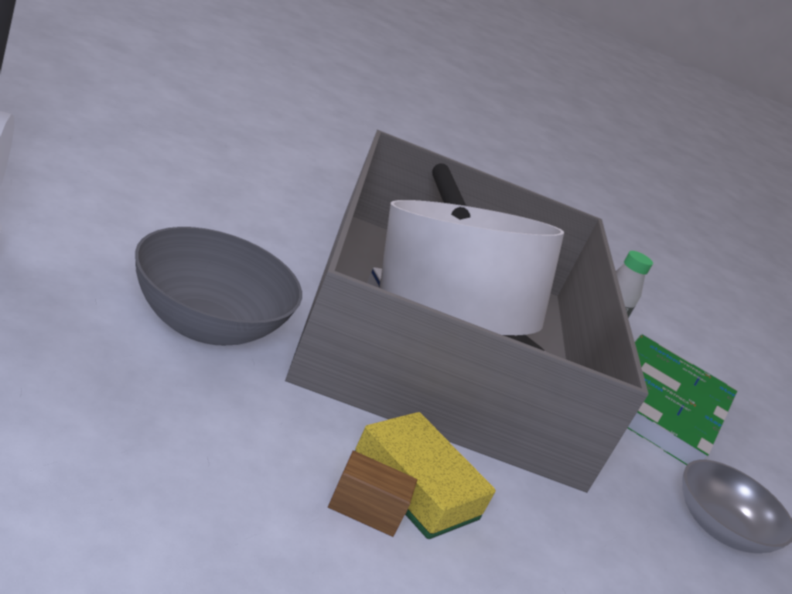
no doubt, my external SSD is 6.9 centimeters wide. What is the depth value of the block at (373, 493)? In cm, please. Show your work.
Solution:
Real span ≈ 5.7 cm
Opposite edges: (339, 478), (407, 509)
Apparent span = sqrt((407 - 339)^2 + (509 - 478)^2) = 75 px
Focal length ≈ 960 px
Distance = focal length * real span / apparent span = 960 * 5.7 / 75 = 73.0 cm
